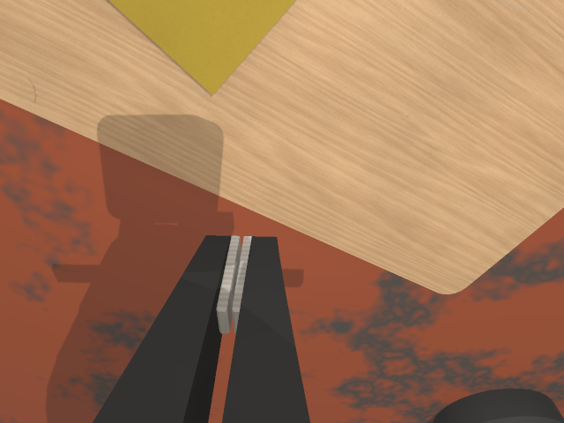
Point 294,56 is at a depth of 12.3 cm.
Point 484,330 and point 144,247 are 20.2 cm apart.
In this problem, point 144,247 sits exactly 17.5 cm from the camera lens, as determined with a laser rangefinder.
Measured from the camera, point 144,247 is 17.5 cm away.
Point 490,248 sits 17.1 cm from the camera.
